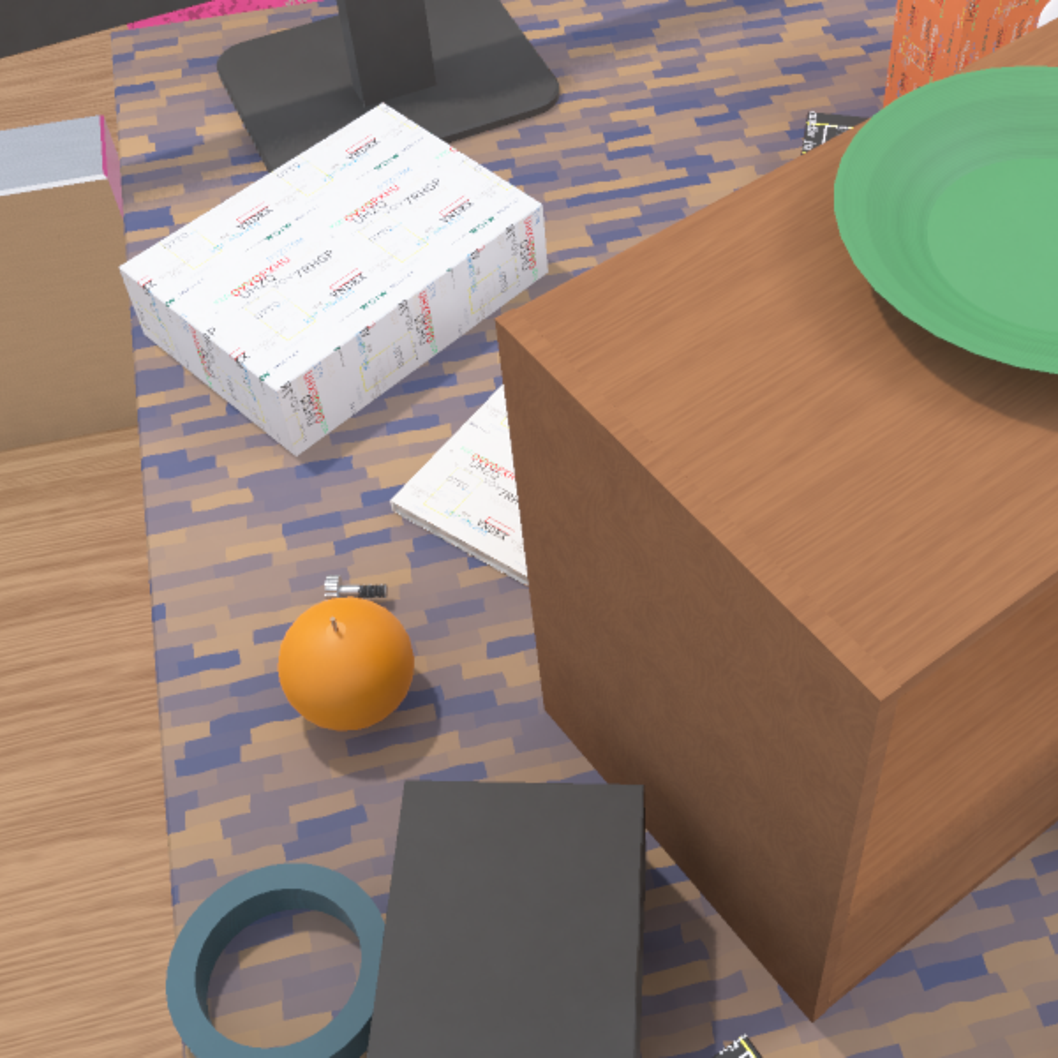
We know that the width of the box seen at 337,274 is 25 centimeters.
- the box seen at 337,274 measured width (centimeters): 25
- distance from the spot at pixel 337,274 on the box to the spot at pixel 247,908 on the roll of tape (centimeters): 43.7
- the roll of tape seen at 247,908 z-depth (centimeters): 82.8
